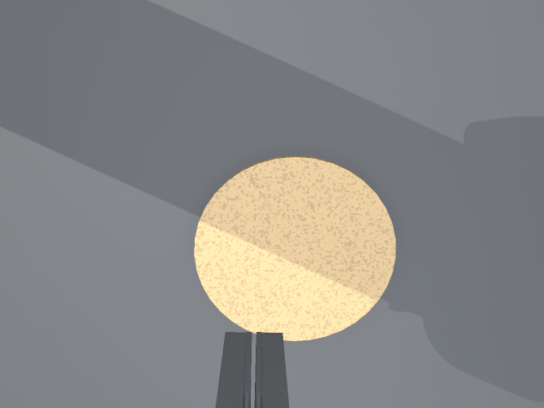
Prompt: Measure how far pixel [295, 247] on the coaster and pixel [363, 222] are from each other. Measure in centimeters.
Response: 3.3 centimetres.

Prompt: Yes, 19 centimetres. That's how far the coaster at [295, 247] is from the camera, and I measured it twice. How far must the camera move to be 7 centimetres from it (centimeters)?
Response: 12 centimetres.

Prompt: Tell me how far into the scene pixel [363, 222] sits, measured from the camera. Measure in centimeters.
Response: 18.6 centimetres.

